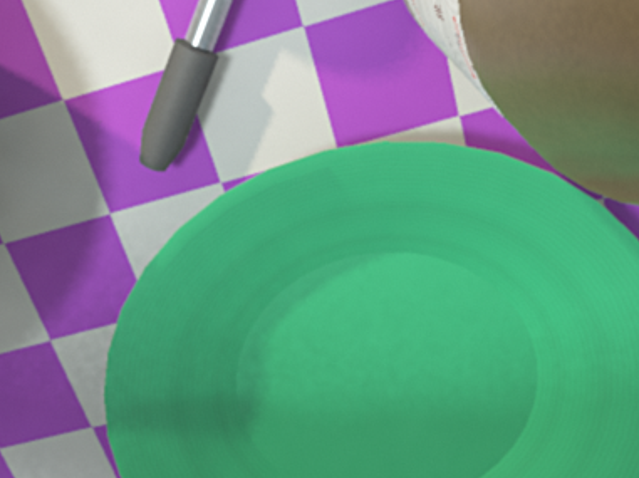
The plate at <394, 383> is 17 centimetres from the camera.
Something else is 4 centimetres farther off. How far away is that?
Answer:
21 centimetres.
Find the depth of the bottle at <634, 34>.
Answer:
Approximately 5.1 centimetres.
